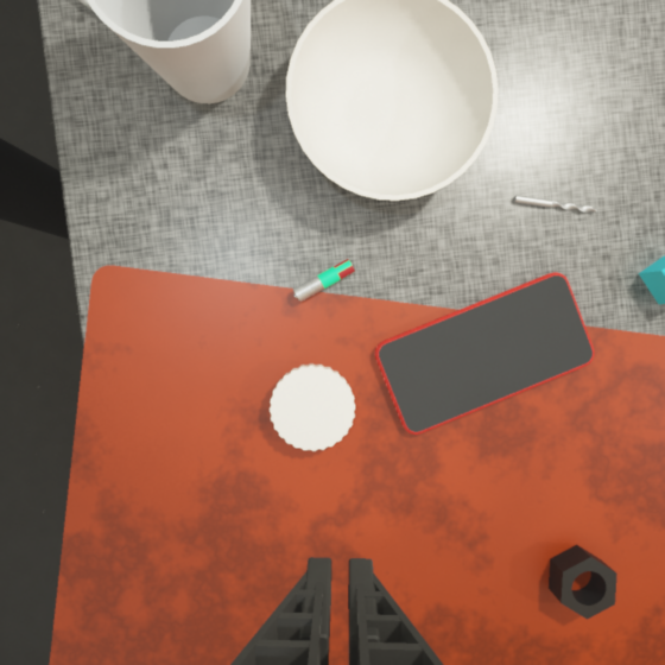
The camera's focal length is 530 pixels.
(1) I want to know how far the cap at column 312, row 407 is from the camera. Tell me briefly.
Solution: In camera coordinates, the cap at column 312, row 407 has a depth of 362 millimetres.
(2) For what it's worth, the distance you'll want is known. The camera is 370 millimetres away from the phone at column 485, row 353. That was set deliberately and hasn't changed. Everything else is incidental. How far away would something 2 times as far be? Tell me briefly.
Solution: Going by the figure you gave, it's 740 millimetres.
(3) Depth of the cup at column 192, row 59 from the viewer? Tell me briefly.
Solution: The camera sees the cup at column 192, row 59 at a depth of 282 millimetres.
